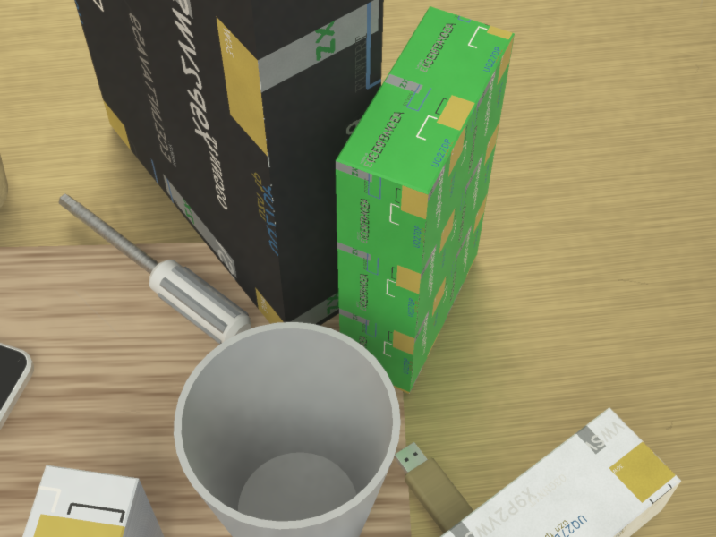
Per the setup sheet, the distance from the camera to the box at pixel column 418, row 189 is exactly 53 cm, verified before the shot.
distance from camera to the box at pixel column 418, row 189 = 53 cm
